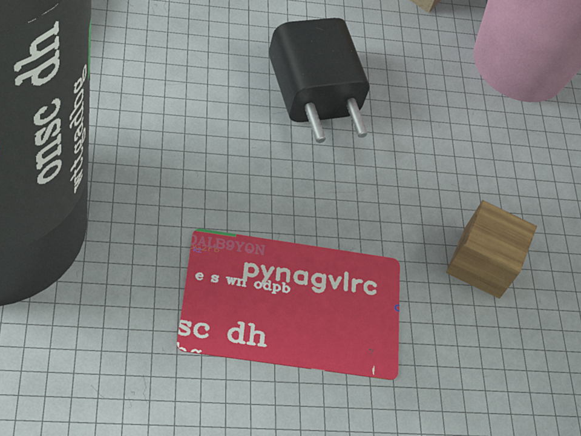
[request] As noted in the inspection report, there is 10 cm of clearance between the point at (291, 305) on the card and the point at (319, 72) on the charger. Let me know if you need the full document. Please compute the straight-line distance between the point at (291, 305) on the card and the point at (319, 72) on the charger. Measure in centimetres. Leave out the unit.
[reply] 10
